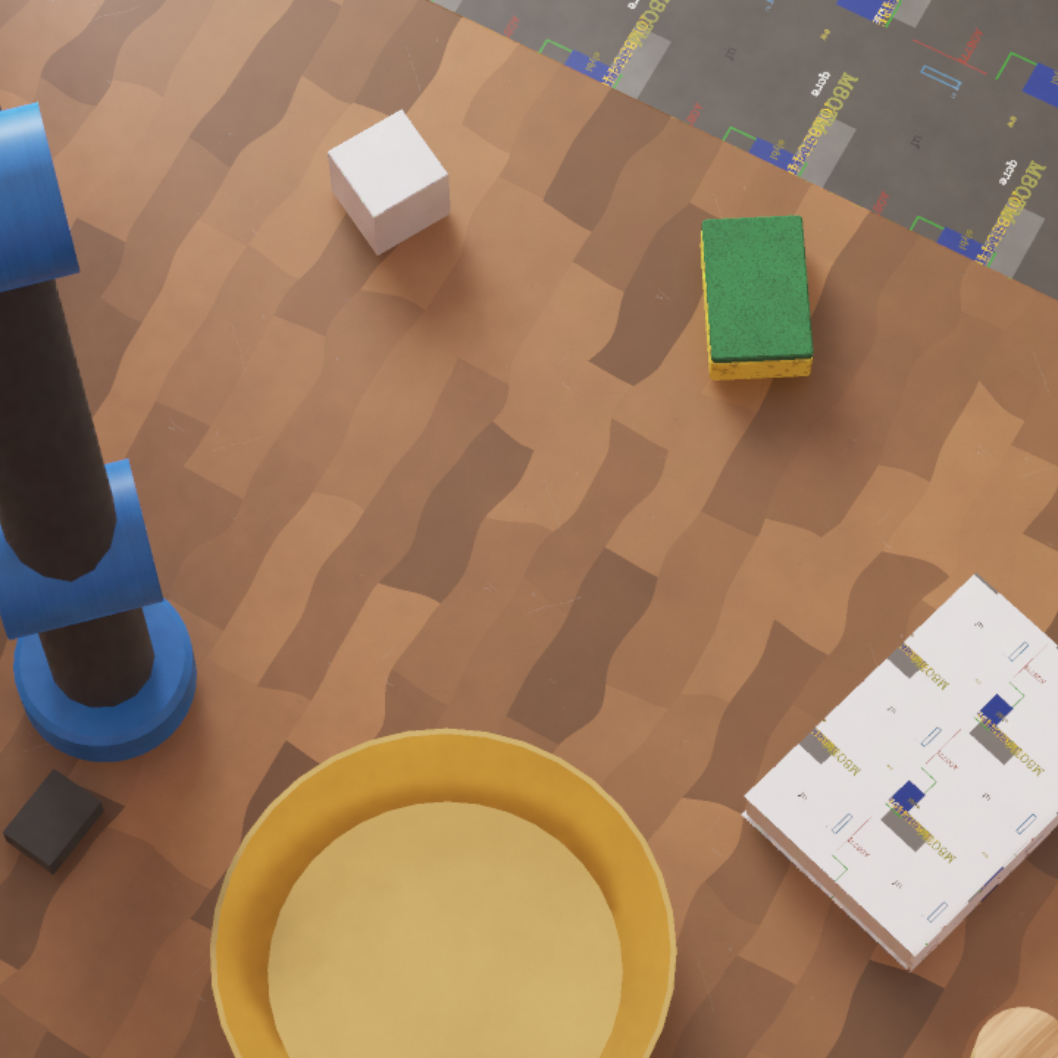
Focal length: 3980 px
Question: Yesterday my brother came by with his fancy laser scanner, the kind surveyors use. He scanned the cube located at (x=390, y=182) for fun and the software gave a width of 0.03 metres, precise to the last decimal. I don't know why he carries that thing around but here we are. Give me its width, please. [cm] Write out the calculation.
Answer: True span = 3.0 cm (as stated)
Answer: 3.0 cm
